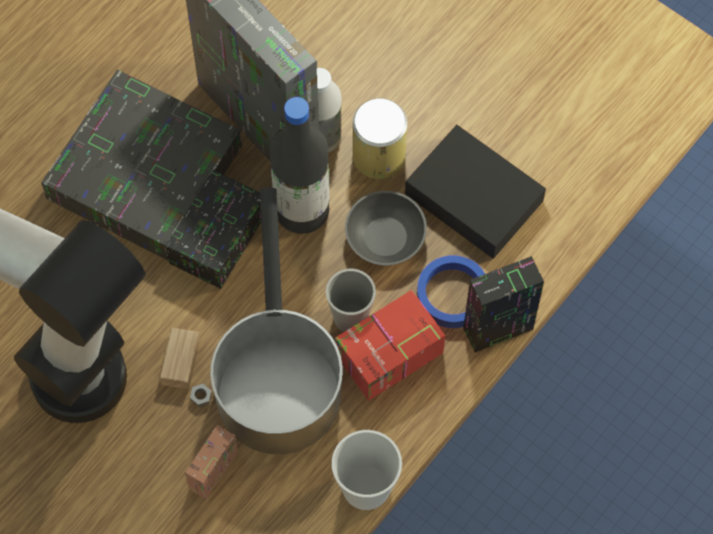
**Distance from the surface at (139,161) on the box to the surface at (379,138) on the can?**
My estimate is 0.33 m.

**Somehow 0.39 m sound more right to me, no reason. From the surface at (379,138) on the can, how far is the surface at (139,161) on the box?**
About 0.33 m apart.

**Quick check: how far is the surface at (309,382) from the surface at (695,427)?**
It's about 1.1 m.

